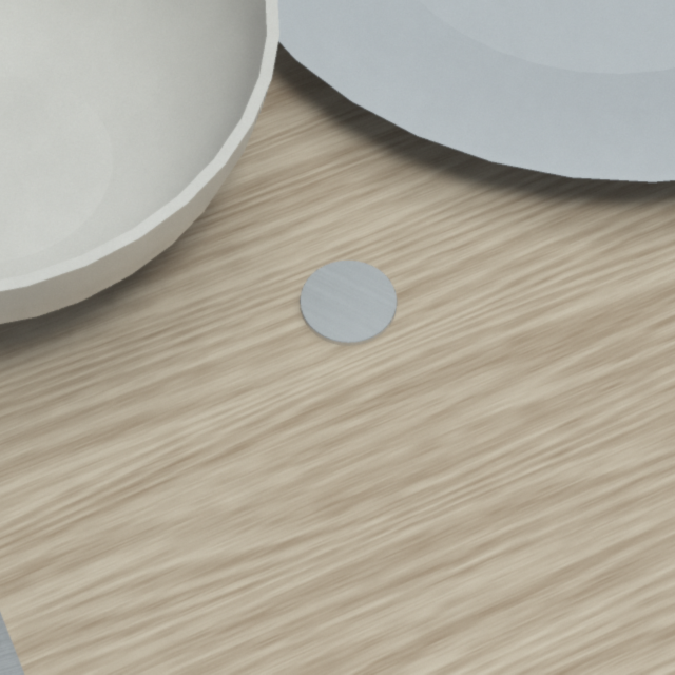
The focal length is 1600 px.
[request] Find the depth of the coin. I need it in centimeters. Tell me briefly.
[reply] 41.3 cm from the camera.
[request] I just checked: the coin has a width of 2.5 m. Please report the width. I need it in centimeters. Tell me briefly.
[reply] I think there's been a mix-up: it looks like 2.5 cm, not 2.5 m.
